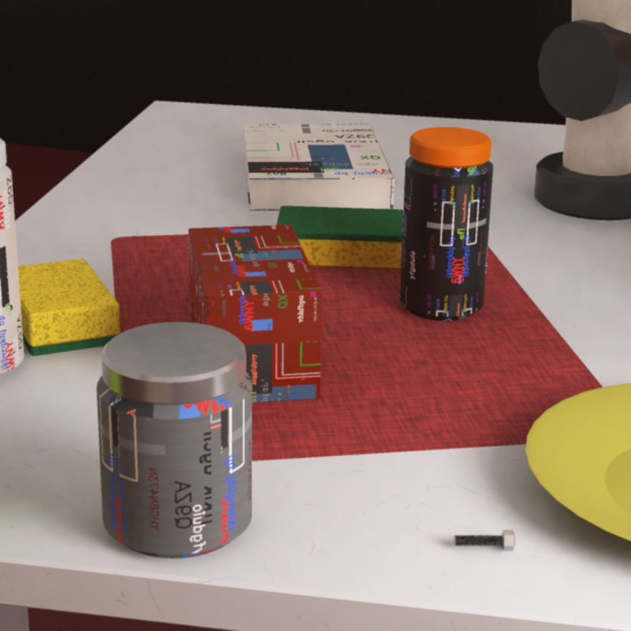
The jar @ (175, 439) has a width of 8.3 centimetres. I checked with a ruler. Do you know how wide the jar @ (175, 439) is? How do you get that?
Actual span = 8.3 cm (as stated)
No estimate is needed, so the answer is 8.3 cm.
